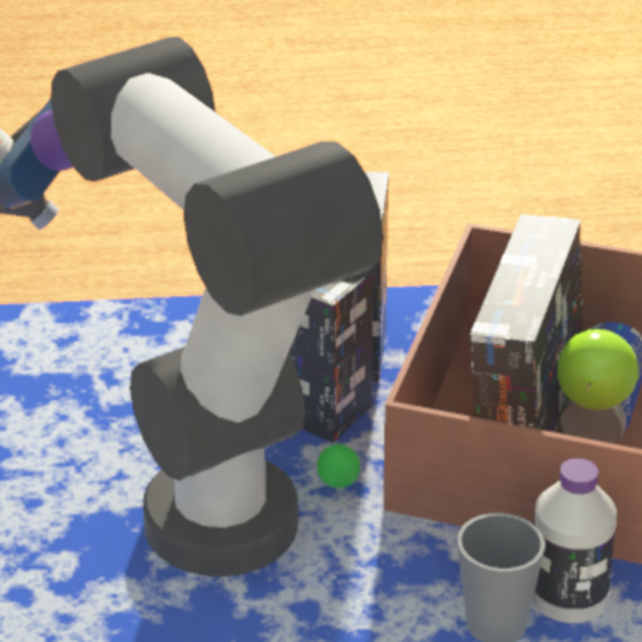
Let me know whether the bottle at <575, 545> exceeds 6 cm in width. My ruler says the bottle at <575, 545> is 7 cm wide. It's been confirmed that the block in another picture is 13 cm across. yes
